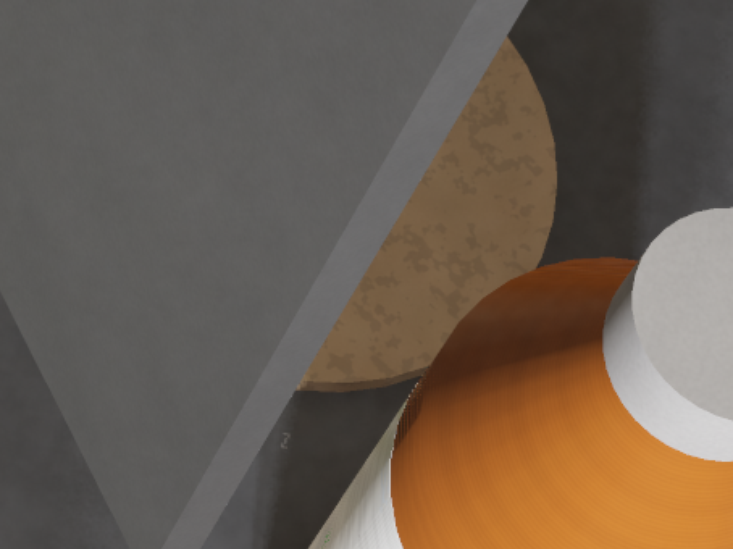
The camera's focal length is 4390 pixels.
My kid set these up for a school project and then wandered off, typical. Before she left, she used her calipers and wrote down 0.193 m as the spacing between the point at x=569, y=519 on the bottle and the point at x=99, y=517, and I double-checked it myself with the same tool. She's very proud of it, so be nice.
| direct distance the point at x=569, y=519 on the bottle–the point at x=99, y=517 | 0.193 m |
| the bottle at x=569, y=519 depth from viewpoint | 0.782 m |
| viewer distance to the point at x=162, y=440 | 0.774 m |
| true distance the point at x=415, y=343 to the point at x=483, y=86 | 0.068 m |
